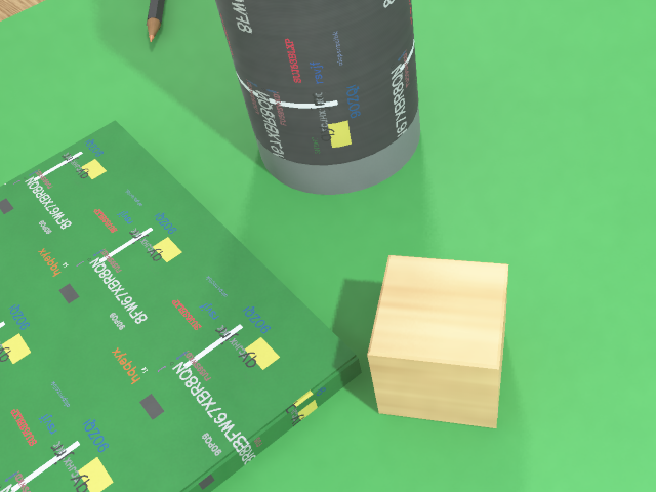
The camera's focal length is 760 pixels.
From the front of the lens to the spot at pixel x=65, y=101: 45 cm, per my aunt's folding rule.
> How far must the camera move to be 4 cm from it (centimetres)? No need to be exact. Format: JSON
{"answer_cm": 41}
